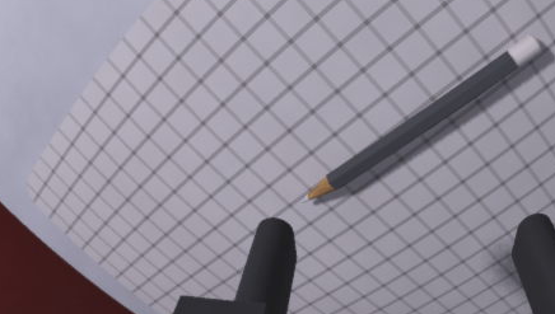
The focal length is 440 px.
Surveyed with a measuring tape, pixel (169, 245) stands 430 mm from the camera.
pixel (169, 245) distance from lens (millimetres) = 430
